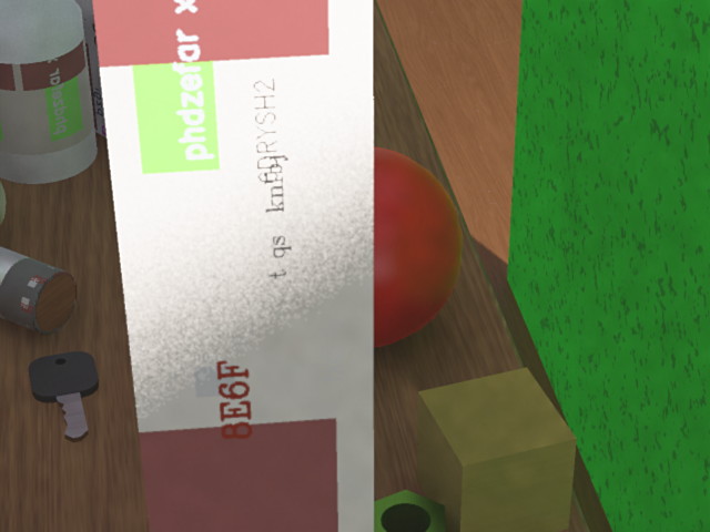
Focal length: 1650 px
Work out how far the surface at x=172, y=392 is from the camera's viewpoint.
I'd estimate 35.1 centimetres.
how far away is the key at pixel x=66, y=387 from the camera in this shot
61.2 centimetres, roughly.
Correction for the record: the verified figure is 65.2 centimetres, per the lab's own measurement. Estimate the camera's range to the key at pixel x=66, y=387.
The camera is 65.2 centimetres from the key at pixel x=66, y=387.
